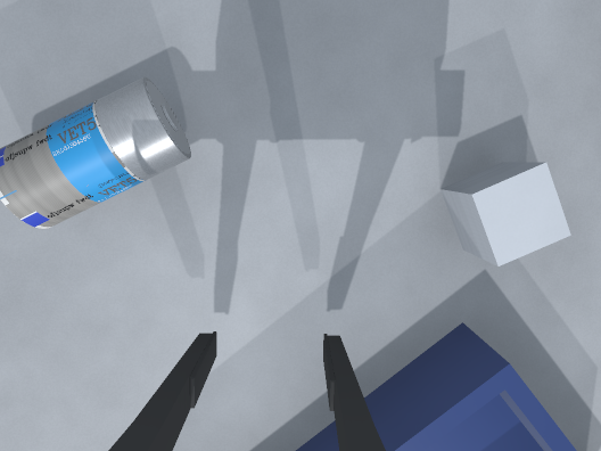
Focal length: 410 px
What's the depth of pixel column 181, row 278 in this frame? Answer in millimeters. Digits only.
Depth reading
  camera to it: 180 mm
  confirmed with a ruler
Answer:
180
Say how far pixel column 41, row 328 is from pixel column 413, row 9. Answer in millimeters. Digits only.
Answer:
210
